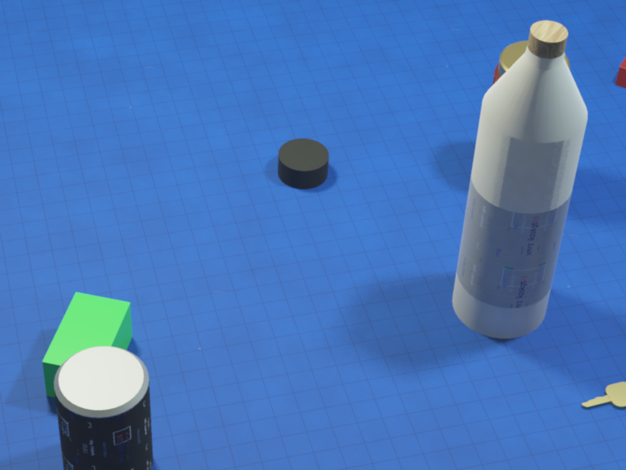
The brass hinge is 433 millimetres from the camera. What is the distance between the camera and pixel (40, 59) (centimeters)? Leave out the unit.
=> 163.3
